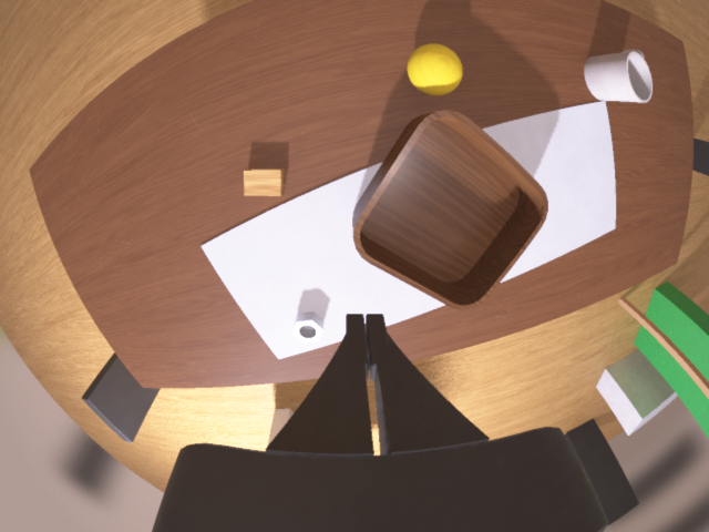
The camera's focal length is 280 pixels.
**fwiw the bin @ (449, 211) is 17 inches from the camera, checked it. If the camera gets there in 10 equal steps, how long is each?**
It works out to 1.7 inches.

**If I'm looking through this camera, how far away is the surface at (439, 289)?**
The surface at (439, 289) has a depth from the camera of 17.2 inches.

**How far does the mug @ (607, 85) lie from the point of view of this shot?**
Measured from the camera, the mug @ (607, 85) is 10.7 inches away.

